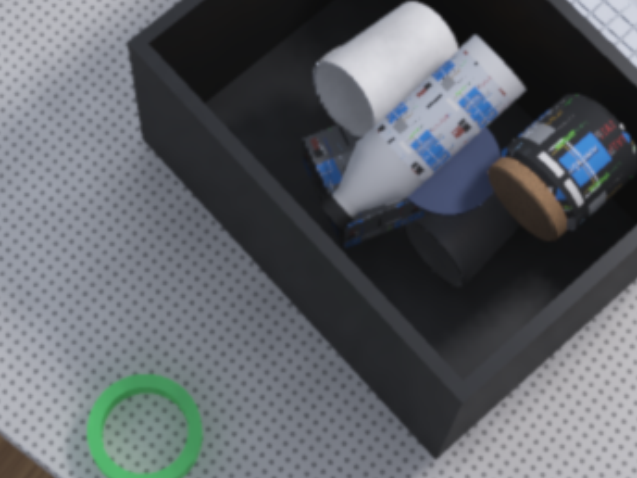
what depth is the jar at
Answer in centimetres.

148 cm

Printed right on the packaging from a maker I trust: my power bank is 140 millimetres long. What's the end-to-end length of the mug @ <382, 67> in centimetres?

12 cm

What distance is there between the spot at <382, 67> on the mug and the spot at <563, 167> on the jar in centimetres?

17 cm

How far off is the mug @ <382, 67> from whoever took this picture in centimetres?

151 cm

